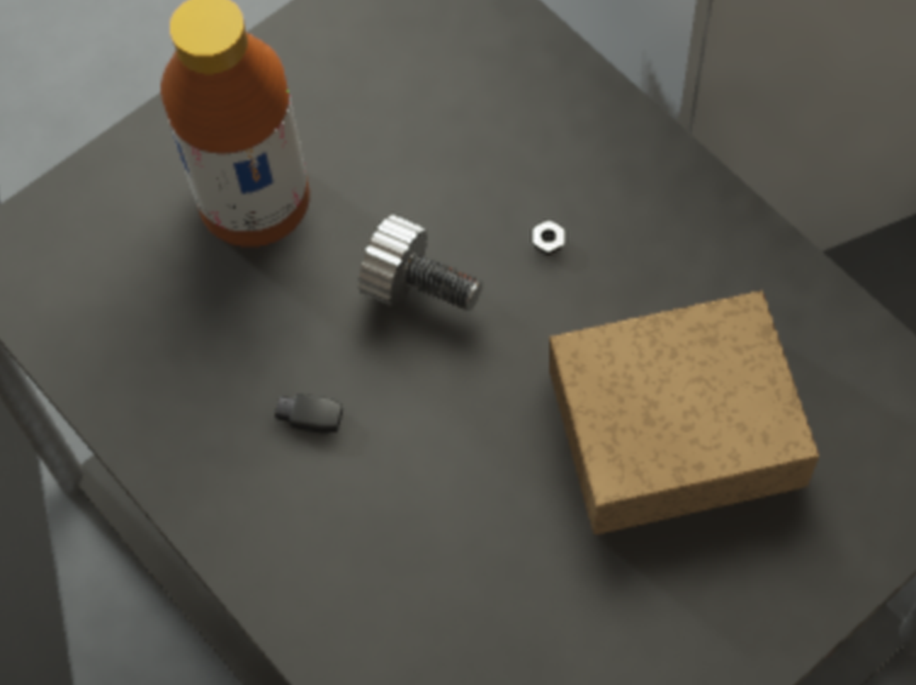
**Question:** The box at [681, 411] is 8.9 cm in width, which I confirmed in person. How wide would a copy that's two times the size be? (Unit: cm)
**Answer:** 17.8 cm

